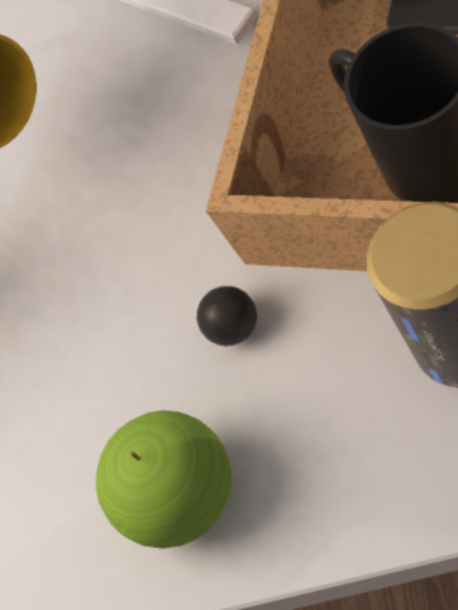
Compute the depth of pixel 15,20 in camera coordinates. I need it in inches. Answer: 40.8
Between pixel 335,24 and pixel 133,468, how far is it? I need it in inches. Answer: 15
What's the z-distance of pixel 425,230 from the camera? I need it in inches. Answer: 26.4
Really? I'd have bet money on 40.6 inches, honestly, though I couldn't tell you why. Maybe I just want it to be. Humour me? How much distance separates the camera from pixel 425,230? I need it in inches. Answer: 26.4
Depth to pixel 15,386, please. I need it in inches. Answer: 34.4
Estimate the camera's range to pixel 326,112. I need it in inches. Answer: 34.6
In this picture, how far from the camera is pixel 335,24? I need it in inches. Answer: 35.8
